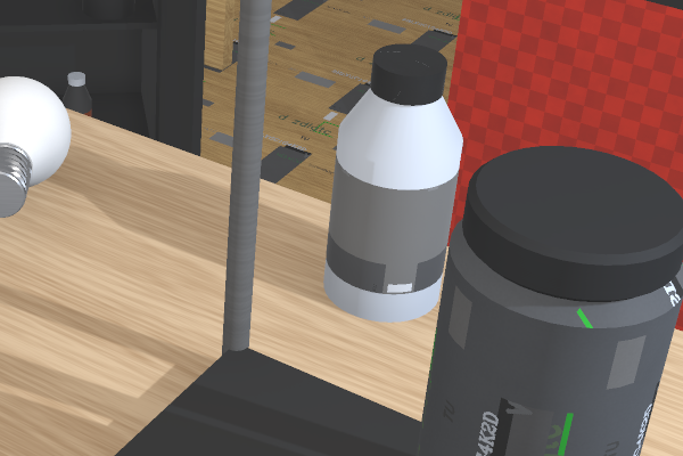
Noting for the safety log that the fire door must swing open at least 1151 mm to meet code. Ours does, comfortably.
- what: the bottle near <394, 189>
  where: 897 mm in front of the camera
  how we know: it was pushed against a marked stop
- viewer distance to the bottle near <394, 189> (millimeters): 897
